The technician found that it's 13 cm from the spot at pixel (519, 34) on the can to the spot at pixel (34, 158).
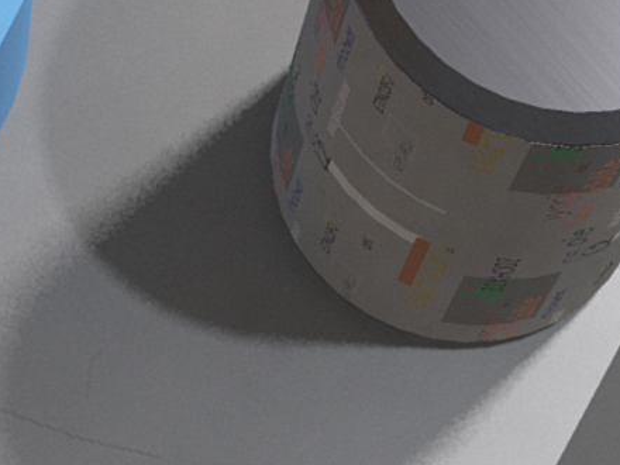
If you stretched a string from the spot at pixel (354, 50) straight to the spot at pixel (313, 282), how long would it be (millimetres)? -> Straight line: 91 mm.
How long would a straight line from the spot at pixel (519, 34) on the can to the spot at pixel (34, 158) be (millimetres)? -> According to the information above, 130 mm.
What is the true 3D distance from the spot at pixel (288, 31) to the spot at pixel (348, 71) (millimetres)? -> 93 mm
